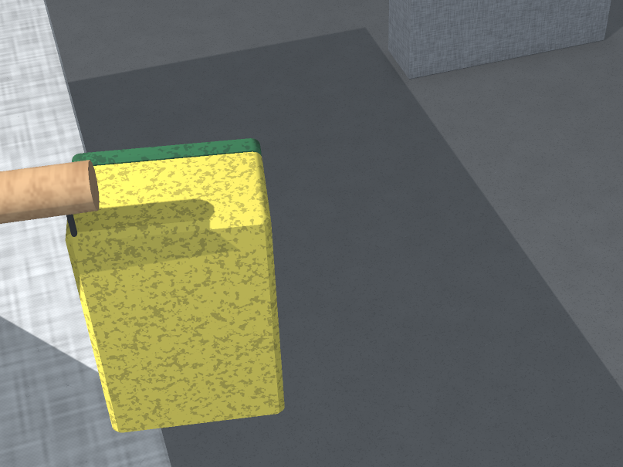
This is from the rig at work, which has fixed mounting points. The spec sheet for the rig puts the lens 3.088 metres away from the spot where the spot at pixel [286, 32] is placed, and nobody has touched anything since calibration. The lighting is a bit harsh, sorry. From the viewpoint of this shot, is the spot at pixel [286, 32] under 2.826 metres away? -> no
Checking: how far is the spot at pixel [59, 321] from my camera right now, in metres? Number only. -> 0.949
